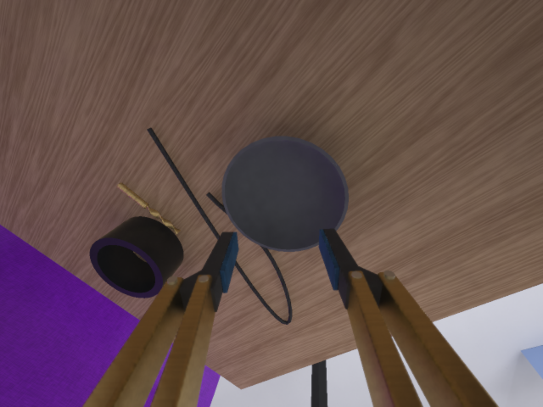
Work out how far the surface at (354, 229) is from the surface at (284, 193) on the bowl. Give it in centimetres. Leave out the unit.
8.6
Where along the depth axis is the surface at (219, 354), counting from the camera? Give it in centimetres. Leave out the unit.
40.8
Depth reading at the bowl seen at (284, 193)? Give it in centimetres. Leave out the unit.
23.4
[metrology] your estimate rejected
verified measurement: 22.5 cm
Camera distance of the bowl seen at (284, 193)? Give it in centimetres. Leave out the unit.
22.5
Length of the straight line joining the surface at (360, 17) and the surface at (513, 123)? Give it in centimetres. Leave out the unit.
14
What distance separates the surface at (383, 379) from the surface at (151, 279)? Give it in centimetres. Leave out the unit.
30.3
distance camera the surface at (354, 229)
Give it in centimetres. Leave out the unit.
23.3
